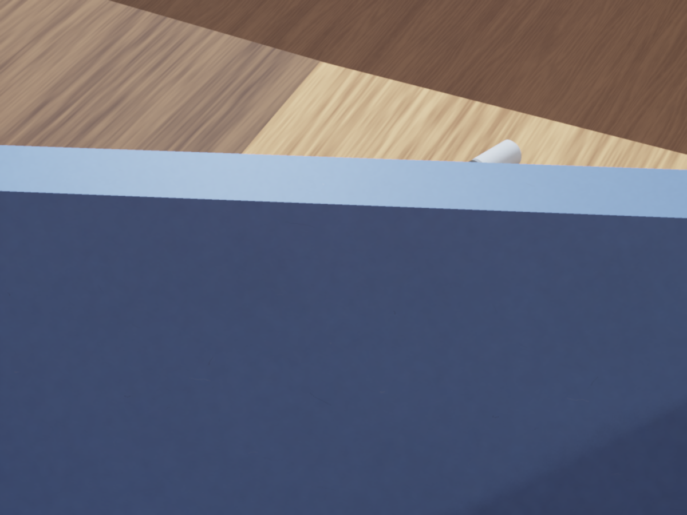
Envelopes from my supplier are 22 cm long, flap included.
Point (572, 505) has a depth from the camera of 30.7 cm.
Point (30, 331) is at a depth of 29 cm.
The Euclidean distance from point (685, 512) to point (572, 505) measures 2.2 cm.
